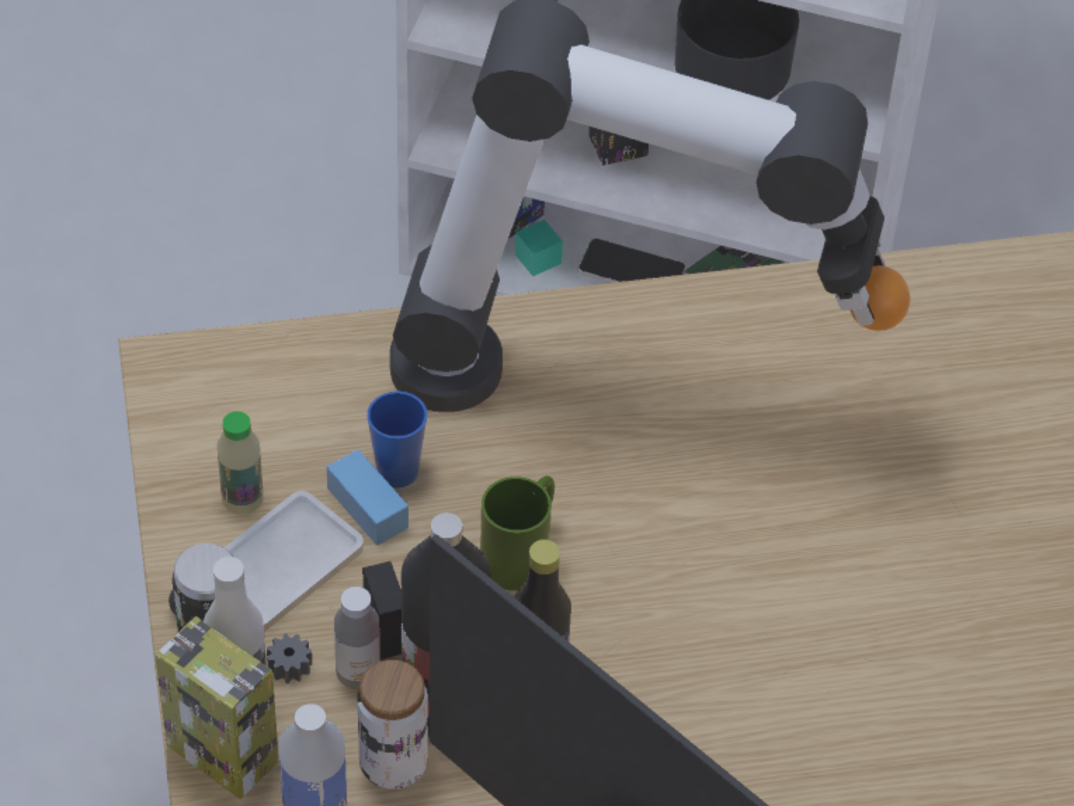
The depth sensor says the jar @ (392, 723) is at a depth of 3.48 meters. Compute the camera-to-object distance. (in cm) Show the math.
Depth = 348.0 cm (from the question)
So the depth is 348.0 cm.
